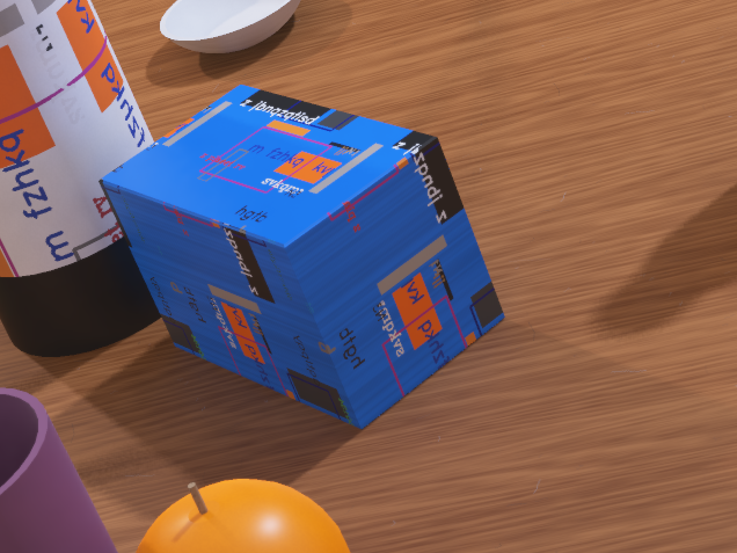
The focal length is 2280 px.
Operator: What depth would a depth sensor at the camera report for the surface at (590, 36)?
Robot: 100.2 centimetres.
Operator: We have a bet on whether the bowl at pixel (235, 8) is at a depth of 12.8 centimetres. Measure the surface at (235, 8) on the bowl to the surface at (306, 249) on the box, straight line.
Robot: 40.9 centimetres.
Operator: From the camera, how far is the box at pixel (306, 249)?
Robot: 76.9 centimetres.
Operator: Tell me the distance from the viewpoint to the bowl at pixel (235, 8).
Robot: 115.5 centimetres.
